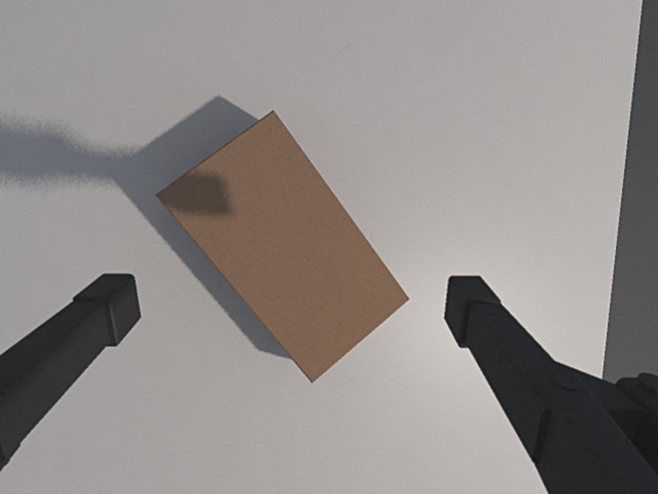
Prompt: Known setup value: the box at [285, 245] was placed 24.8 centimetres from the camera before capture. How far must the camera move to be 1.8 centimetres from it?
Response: That comes to 23 centimetres.

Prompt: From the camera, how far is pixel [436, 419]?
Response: Measured from the camera, pixel [436, 419] is 32.9 centimetres away.

